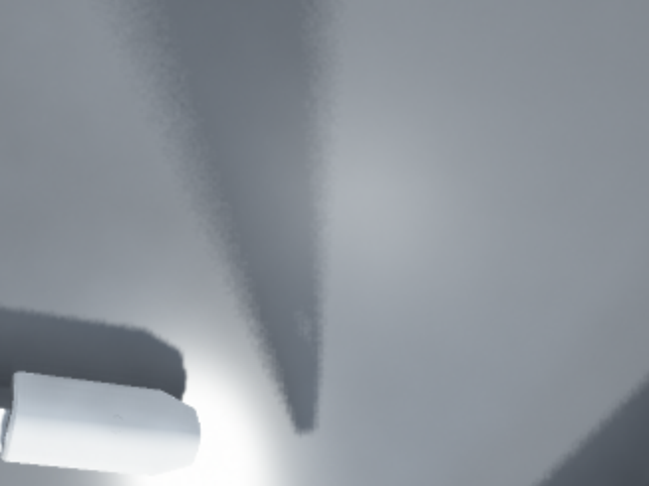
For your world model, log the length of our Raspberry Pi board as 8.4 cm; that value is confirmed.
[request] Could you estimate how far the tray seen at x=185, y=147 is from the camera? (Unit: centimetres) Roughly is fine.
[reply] 10
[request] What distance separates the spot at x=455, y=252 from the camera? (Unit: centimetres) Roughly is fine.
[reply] 13
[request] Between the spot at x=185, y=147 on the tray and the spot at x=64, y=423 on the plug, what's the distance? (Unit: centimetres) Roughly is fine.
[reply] 4
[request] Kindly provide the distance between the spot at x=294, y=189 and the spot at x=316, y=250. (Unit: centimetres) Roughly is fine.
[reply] 1
